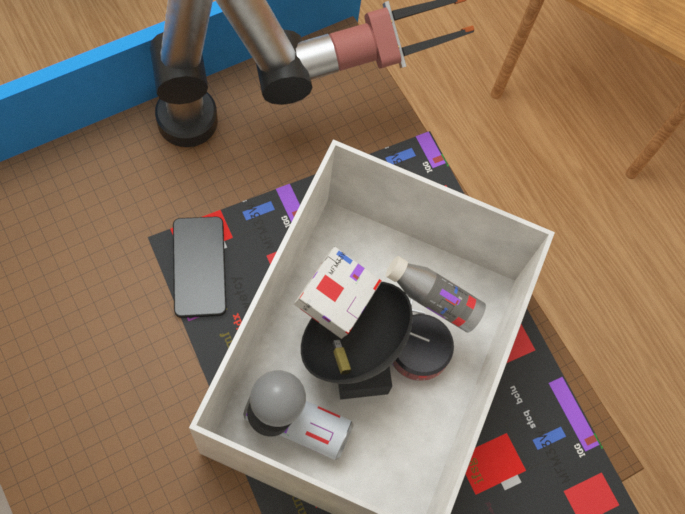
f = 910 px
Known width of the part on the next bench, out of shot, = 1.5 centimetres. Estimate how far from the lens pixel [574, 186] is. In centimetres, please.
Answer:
218 centimetres
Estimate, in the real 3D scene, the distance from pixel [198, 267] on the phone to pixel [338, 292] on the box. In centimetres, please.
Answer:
23 centimetres
